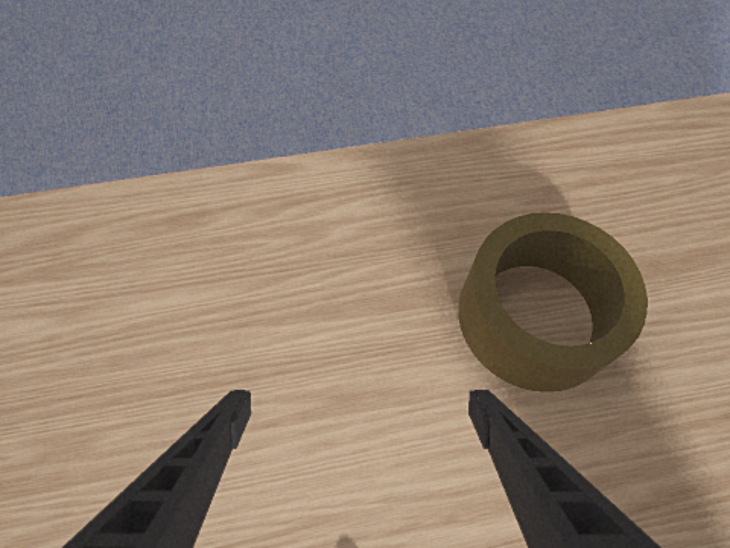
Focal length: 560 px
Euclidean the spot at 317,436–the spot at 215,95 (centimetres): 150.1
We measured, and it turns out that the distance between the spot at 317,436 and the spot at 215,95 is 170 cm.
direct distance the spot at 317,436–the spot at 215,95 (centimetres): 170
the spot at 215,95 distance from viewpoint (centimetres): 185.5
